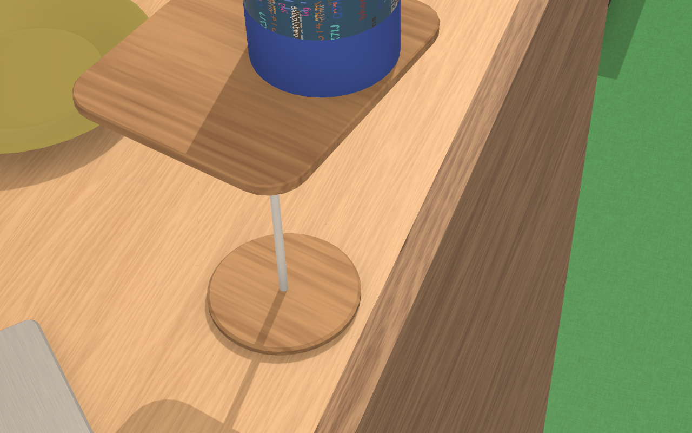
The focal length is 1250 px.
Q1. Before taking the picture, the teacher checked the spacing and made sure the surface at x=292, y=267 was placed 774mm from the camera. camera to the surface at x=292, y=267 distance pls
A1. The answer is 774mm.

